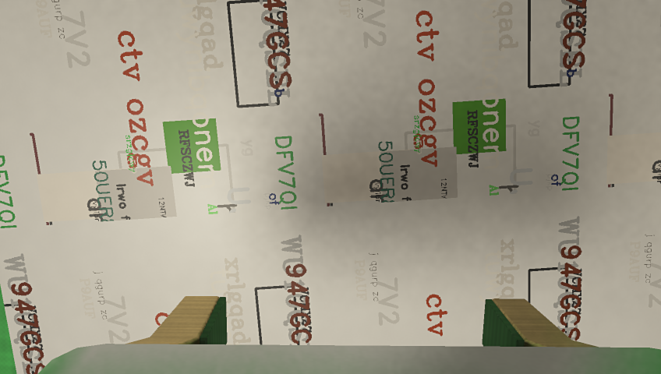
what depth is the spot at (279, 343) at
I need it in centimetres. 23.1 centimeters
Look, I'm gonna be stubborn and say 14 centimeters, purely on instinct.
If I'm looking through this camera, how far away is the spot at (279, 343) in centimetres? 23.1 centimeters
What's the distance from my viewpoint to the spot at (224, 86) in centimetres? 21.1 centimeters
